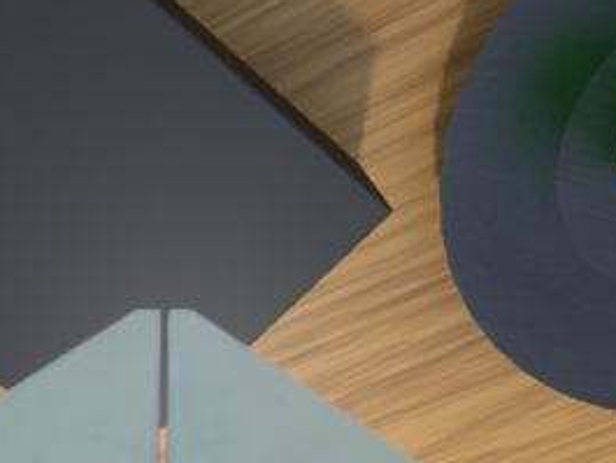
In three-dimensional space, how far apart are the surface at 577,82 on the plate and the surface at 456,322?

9.4 centimeters

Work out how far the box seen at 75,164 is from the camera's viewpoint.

19.2 centimeters

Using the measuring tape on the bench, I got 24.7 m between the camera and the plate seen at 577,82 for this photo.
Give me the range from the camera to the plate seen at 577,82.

It looks closer to 24.7 centimeters, so I'd double-check that 24.7 m.

